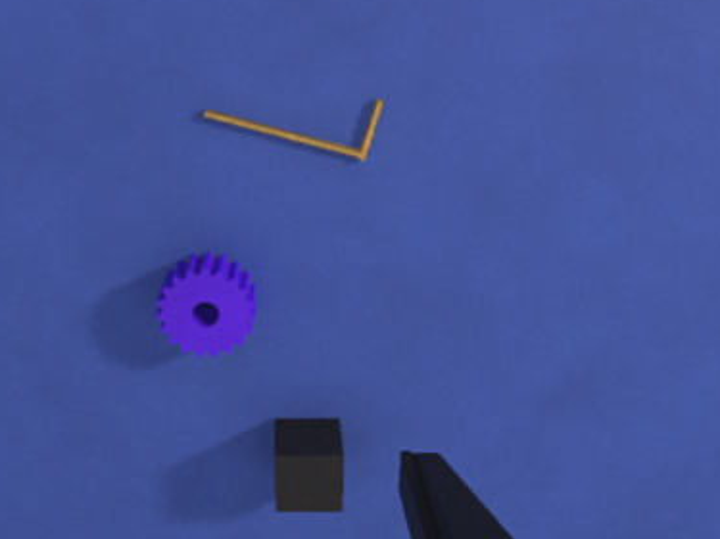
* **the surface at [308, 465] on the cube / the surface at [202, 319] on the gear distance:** 8.3 cm.
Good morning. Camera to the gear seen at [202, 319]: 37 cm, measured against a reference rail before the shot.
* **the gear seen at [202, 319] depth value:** 37 cm.
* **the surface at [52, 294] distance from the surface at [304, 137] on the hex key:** 13.8 cm.
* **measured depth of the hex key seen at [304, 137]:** 34.9 cm.
